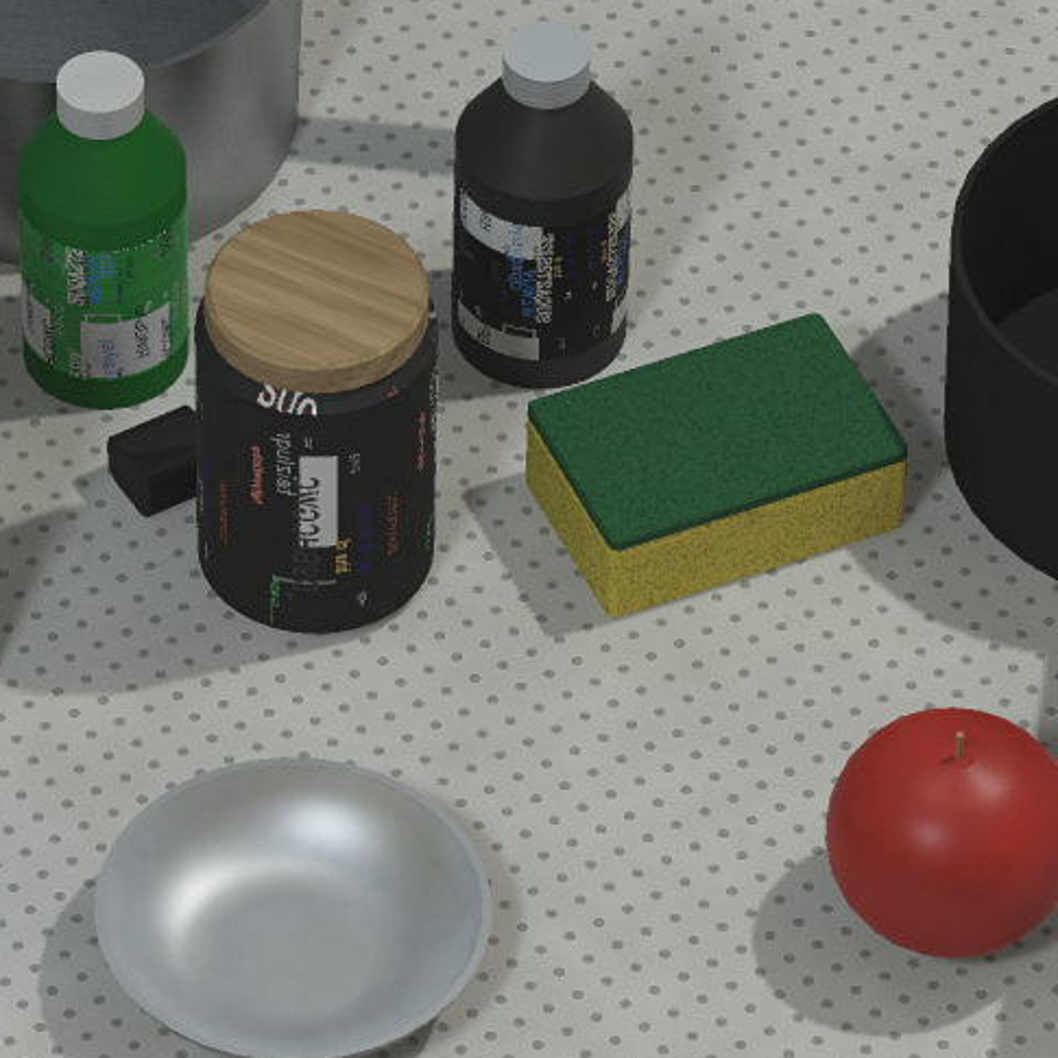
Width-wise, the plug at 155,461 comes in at 3 centimetres.
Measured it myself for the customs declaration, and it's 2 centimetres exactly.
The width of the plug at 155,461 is 2 centimetres.
